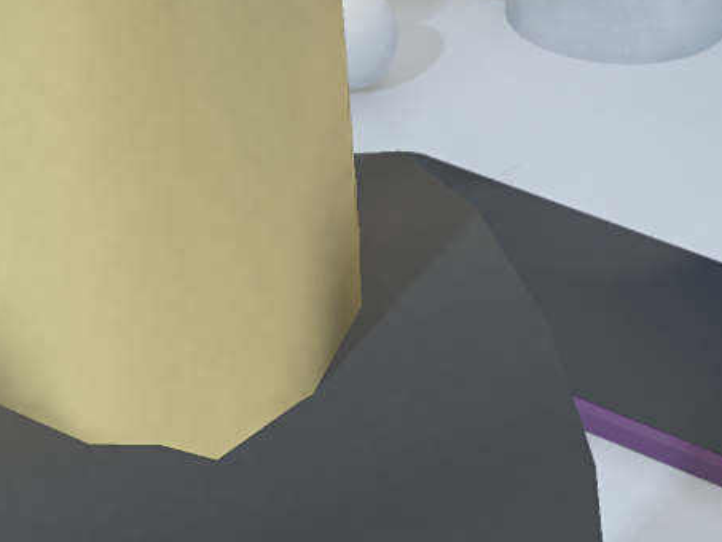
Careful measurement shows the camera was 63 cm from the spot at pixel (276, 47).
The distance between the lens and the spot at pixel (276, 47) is 63 cm.
